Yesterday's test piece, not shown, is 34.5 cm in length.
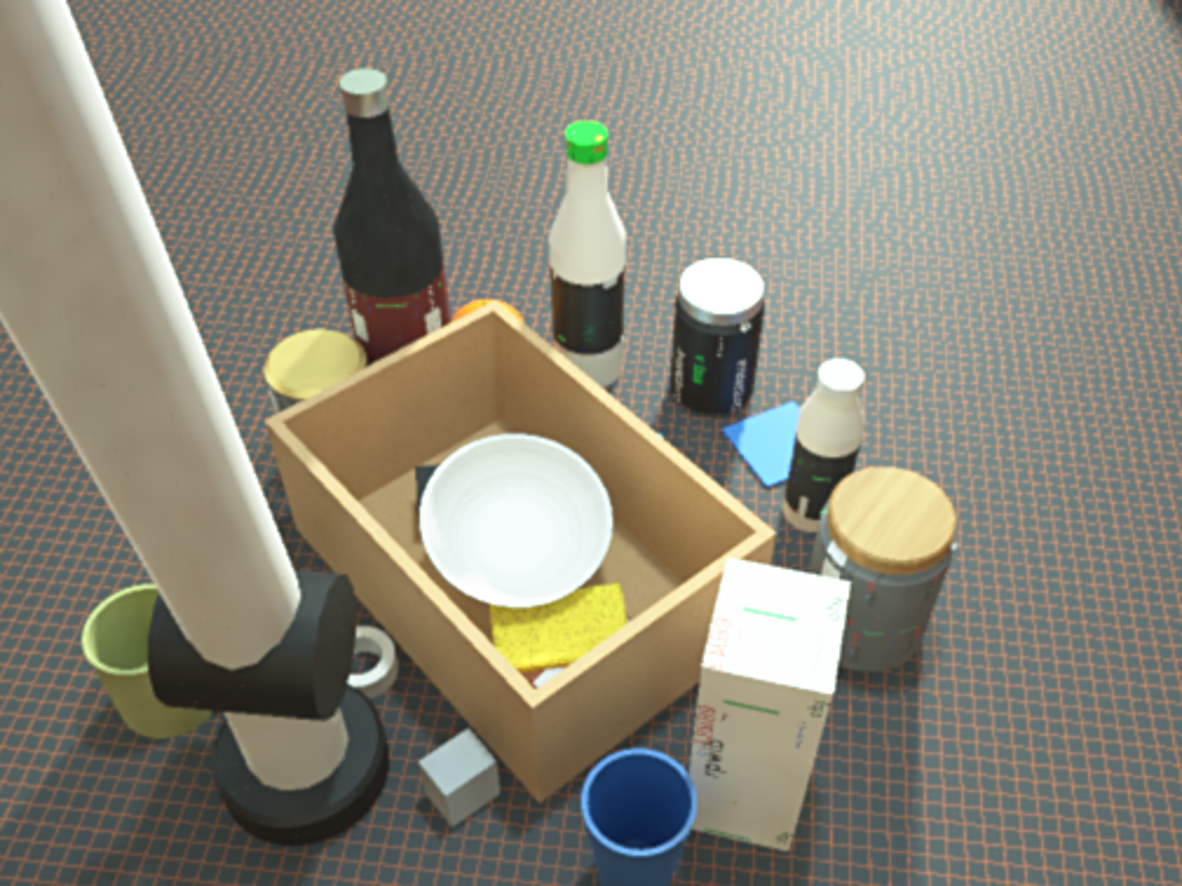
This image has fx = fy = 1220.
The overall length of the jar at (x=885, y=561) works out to 14.2 cm.
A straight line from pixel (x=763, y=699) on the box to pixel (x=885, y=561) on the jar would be 16.4 cm long.
